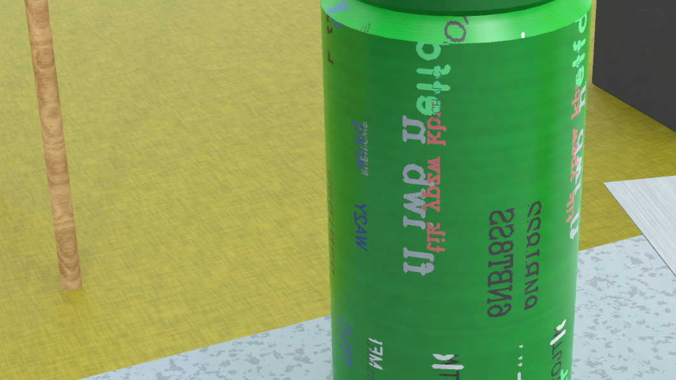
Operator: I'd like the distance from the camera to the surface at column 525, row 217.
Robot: 13.6 inches
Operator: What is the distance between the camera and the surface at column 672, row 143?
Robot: 87.6 inches
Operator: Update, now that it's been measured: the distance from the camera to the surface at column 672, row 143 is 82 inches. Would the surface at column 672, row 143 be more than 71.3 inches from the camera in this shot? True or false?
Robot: true
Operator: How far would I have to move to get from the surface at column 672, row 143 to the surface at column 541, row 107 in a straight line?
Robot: 72.1 inches
